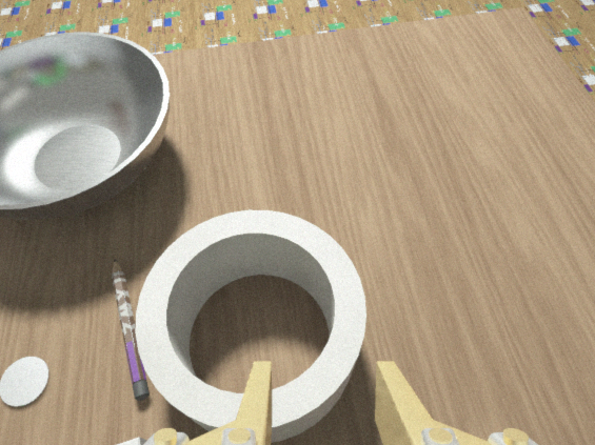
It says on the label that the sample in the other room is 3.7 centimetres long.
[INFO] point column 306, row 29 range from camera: 184 centimetres
